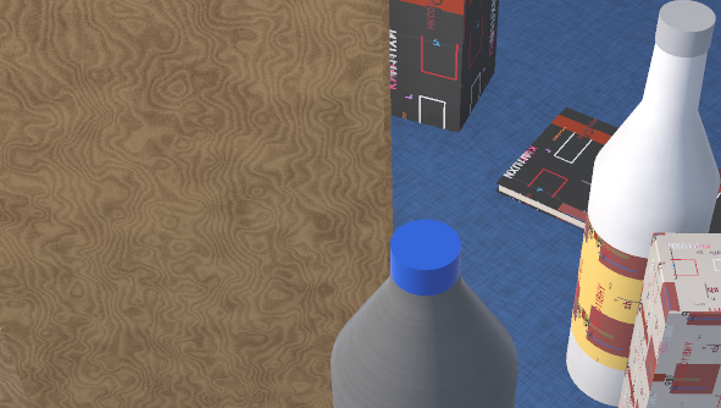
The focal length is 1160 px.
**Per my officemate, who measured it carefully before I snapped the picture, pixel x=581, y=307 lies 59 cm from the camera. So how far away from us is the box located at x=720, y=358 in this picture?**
50.6 cm.

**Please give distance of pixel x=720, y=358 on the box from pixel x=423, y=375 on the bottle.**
It comes to 18.2 cm.

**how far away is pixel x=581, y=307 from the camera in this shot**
That's 59 cm.

